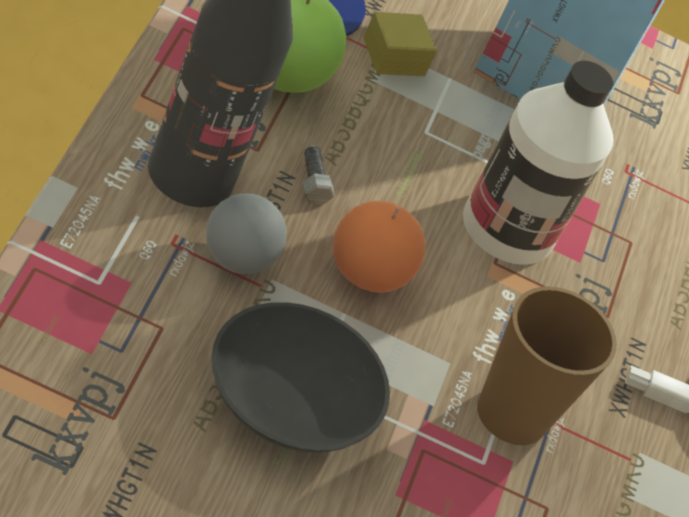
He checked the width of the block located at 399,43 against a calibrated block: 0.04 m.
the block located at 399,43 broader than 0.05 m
no
